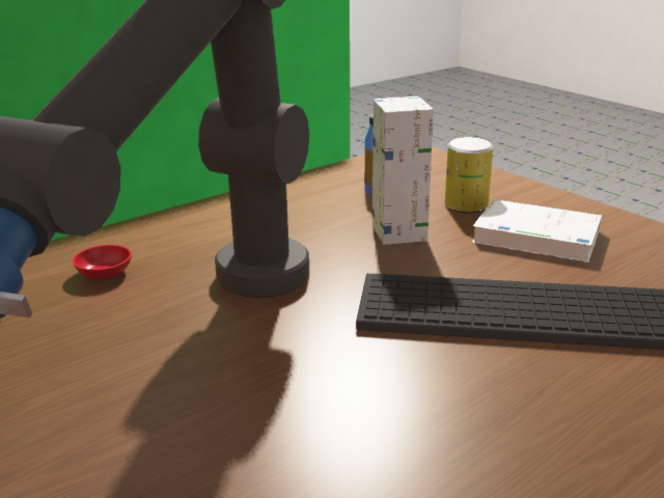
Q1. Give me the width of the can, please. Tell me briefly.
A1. The can measures 7 centimetres across.

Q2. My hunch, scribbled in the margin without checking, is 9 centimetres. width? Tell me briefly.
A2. The physical width of the can comes out to 7 centimetres.

